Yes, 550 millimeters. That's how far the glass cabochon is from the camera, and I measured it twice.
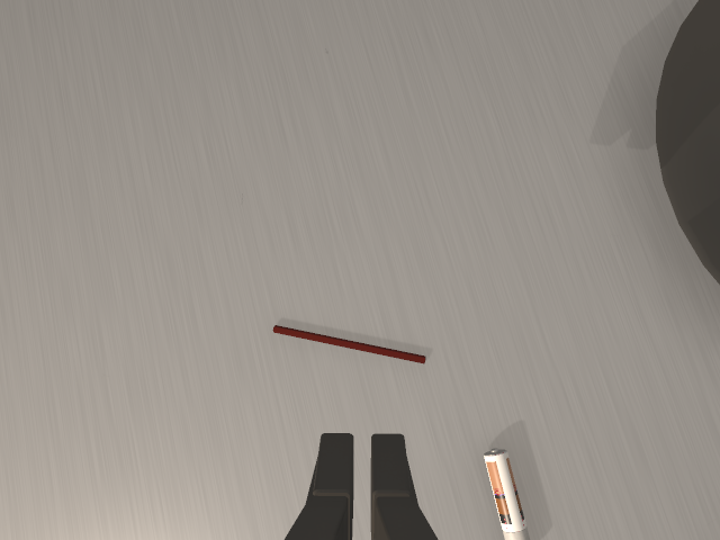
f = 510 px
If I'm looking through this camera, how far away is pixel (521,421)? The depth is 232 millimeters.
